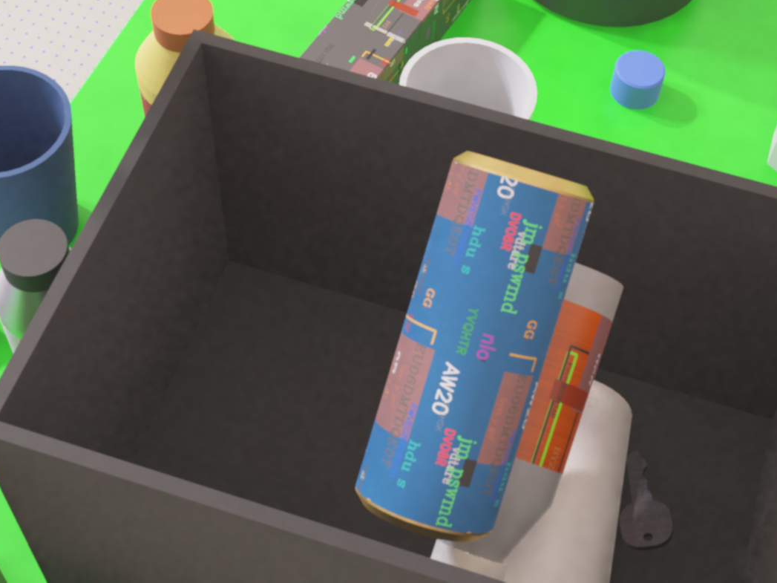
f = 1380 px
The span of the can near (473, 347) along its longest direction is 5.2 in.
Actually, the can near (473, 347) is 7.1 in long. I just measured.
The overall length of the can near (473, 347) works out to 7.1 in.
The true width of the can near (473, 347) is 2.8 in.
